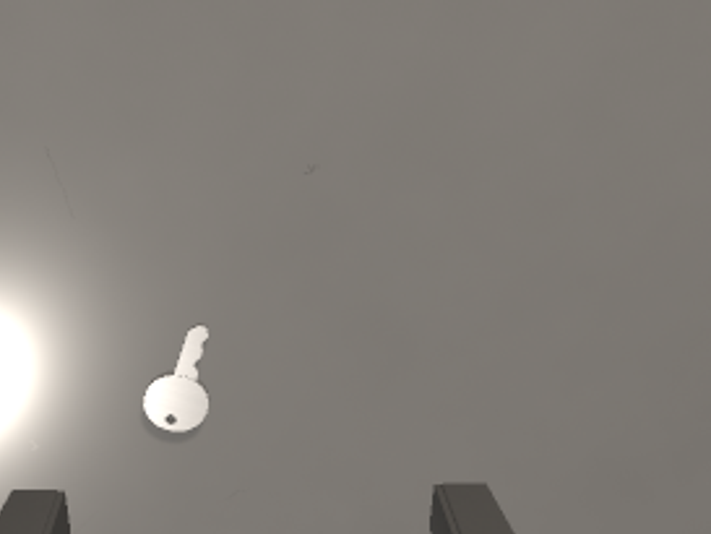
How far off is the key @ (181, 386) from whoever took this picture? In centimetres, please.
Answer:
Somewhere near 25.6 cm.
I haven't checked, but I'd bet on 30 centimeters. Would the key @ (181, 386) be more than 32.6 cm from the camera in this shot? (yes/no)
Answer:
No
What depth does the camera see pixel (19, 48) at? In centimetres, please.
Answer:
Approximately 21.6 cm.
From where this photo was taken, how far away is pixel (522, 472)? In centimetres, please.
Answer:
Pixel (522, 472) sits about 29.1 cm away.
